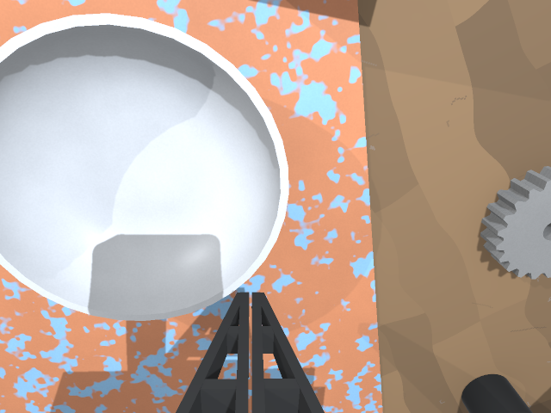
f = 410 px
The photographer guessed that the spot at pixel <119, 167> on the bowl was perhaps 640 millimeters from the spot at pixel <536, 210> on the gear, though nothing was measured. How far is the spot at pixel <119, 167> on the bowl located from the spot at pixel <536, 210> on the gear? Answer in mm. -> The spot at pixel <119, 167> on the bowl and the spot at pixel <536, 210> on the gear are 179 millimeters apart.
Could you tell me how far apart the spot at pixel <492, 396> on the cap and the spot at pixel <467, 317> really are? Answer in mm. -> Measured point to point, the spot at pixel <492, 396> on the cap and the spot at pixel <467, 317> are 50 millimeters apart.
